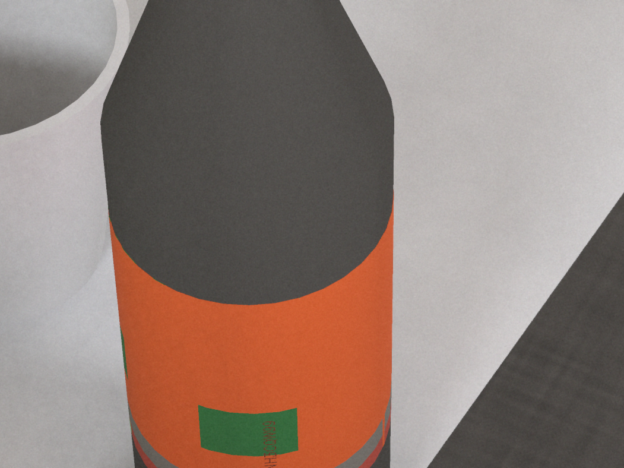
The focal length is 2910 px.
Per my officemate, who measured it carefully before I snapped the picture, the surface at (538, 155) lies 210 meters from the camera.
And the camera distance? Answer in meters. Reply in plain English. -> I think there's been a mix-up: it looks like 0.771 meters, not 210 meters.
